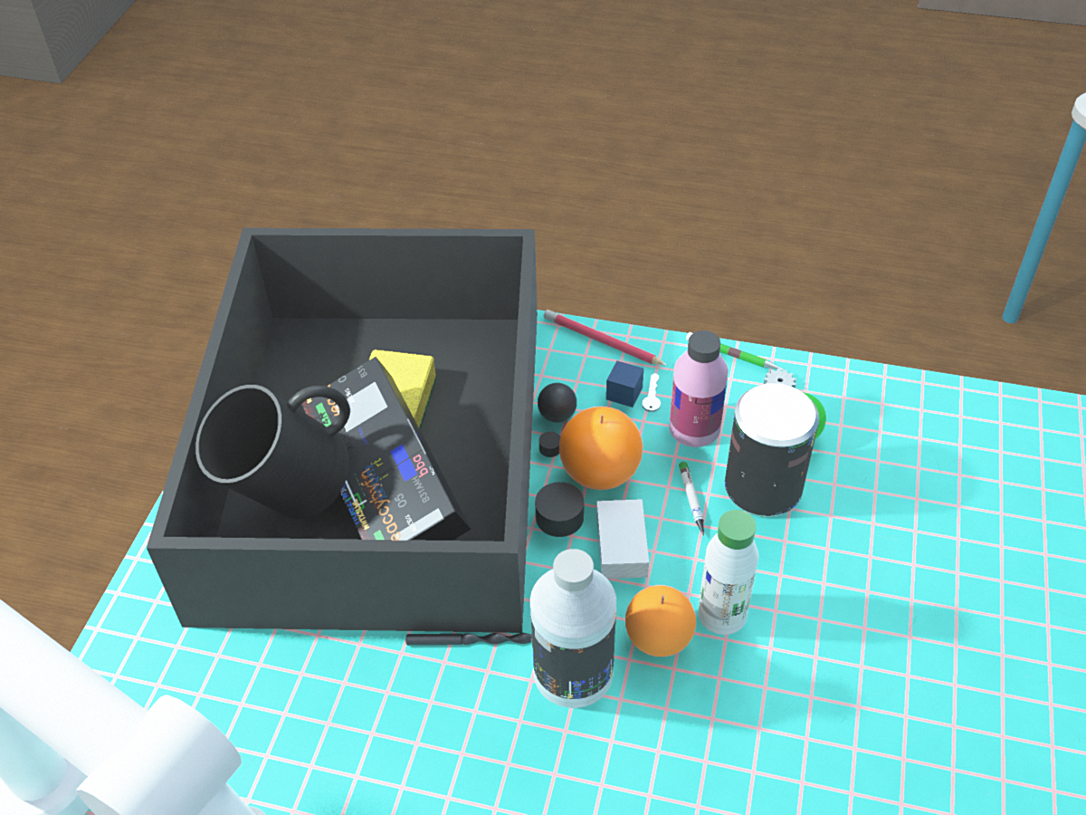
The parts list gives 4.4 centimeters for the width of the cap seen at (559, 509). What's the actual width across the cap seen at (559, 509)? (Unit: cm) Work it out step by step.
Physical size = 4.4 cm (your figure)
No estimate is needed, so the answer is 4.4 cm.
